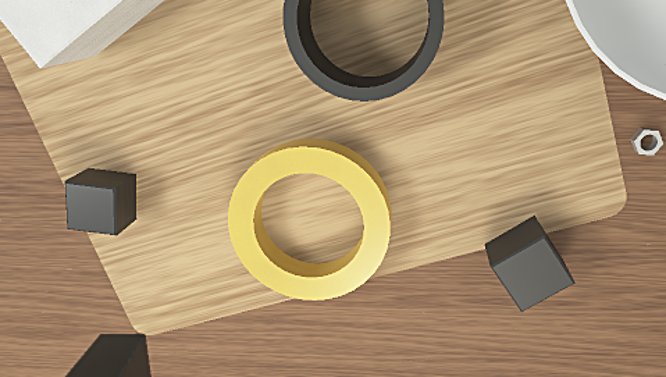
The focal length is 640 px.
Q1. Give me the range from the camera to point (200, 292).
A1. 48.7 cm.

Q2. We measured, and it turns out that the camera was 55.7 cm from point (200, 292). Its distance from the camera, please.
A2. 55.7 cm.

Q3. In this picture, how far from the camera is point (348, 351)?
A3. 55.7 cm.

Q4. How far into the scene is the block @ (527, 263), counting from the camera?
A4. 46.2 cm.

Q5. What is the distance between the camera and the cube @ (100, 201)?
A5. 49.8 cm.

